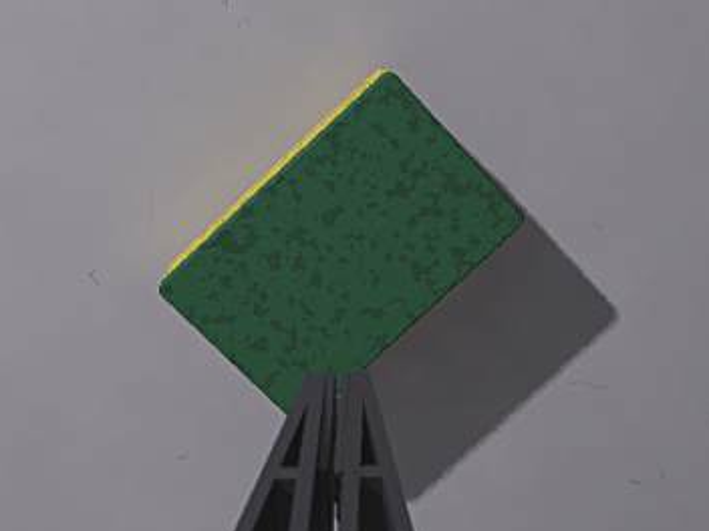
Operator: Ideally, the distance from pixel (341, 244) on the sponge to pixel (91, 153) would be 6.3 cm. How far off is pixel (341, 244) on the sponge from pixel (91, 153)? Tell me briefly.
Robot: About 8.5 cm.
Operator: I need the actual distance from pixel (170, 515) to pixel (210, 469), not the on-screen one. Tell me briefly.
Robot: ~2.1 cm
